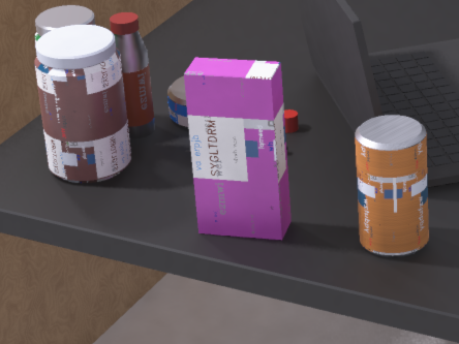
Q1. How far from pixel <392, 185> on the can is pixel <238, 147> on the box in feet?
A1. 0.5 ft

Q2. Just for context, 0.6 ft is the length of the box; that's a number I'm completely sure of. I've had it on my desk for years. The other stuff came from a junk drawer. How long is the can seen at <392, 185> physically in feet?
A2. 0.4 ft

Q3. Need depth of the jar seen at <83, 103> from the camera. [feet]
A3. 6.3 ft

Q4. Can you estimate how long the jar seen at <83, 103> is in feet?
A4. 0.5 ft

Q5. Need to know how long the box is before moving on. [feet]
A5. 0.6 ft

